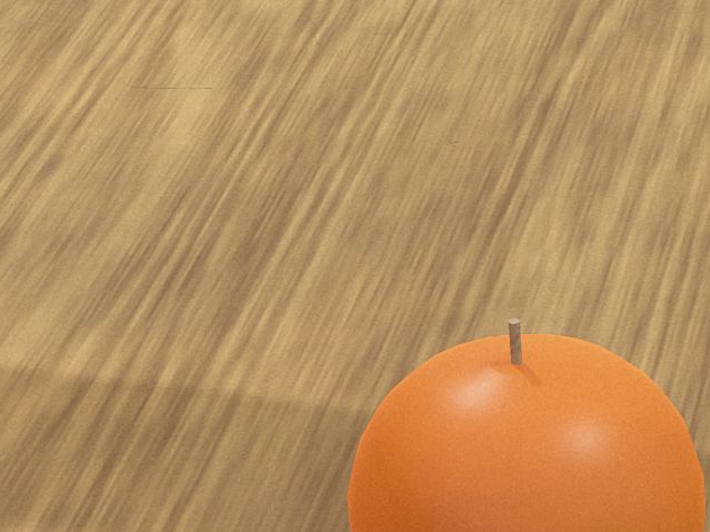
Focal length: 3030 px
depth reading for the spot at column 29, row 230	35.5 inches
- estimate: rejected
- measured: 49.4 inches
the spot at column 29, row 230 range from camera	49.4 inches
